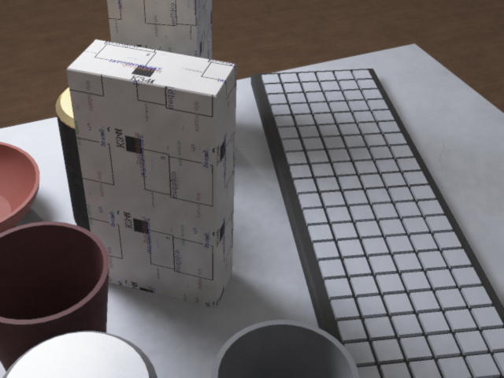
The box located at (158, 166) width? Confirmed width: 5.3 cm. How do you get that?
True span = 5.3 cm (given)
No estimate is needed, so the answer is 5.3 cm.
